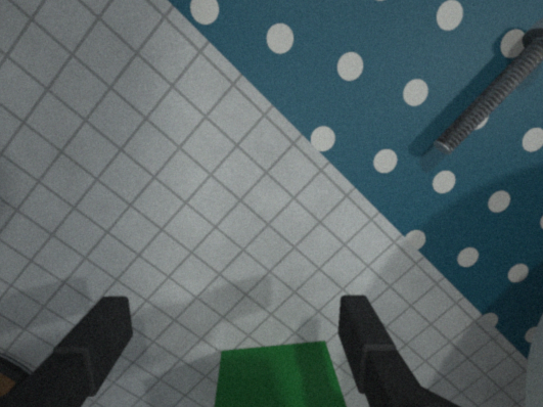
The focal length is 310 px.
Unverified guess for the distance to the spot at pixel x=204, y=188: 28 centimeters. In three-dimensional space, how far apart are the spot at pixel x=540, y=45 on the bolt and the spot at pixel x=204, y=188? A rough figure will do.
Roughly 13 centimeters.
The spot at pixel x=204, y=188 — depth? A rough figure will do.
Roughly 13 centimeters.
